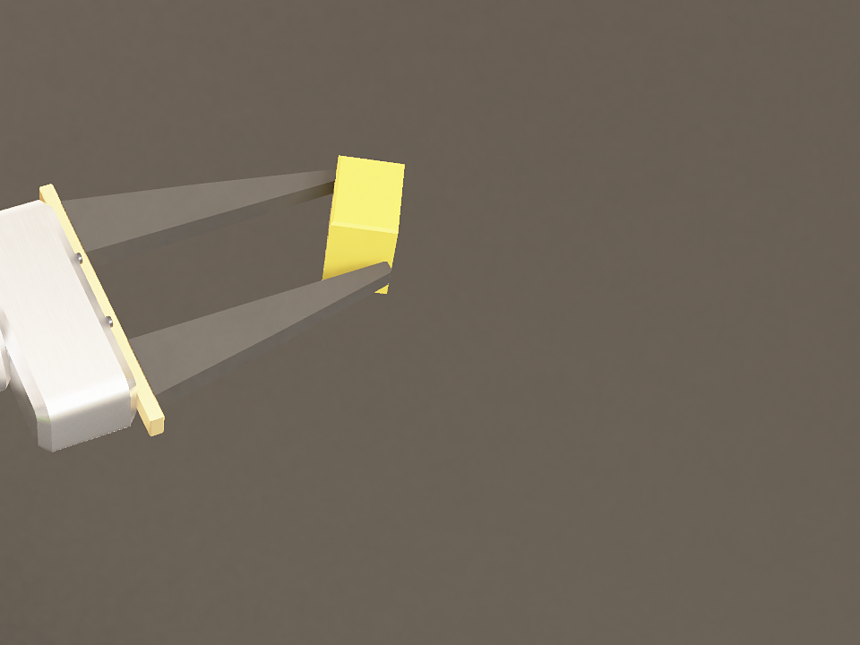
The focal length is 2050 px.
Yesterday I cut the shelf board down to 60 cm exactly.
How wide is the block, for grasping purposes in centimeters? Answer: 2.9 cm
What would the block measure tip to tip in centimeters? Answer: 4.6 cm
